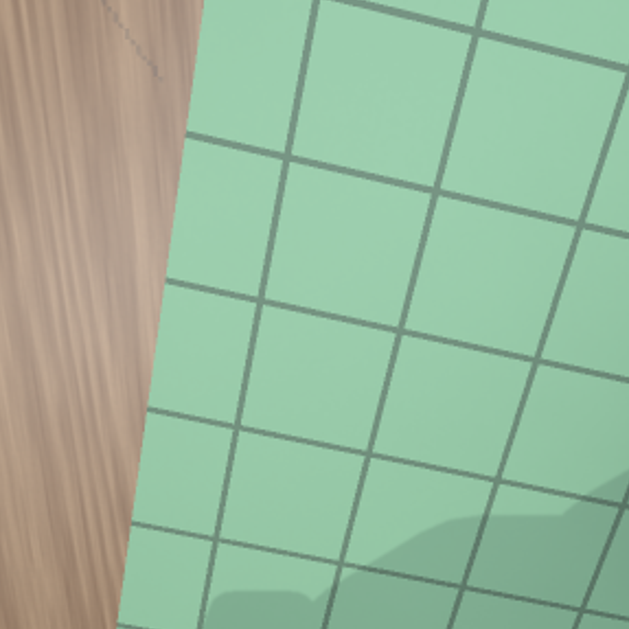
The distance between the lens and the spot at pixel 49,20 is 104 mm.
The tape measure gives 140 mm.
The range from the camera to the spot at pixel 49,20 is 140 mm.
